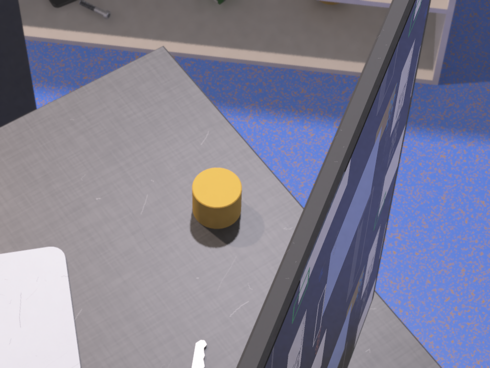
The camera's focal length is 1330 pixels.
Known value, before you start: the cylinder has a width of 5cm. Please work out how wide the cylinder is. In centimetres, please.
5 centimeters
